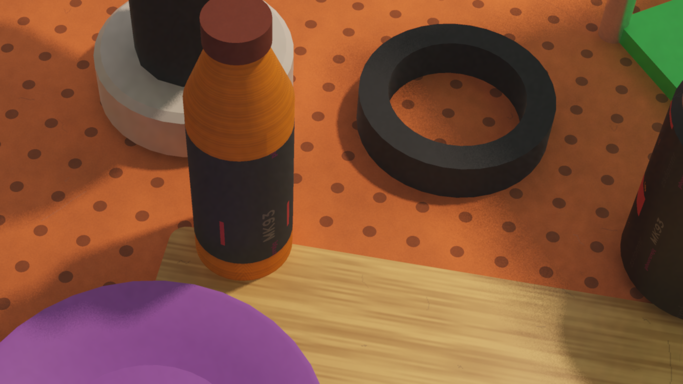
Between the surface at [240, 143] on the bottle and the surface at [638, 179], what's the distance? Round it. approx. 25cm
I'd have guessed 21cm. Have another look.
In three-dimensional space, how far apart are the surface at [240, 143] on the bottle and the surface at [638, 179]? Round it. approx. 25cm
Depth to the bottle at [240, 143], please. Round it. approx. 53cm
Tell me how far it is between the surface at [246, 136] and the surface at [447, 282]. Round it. approx. 15cm
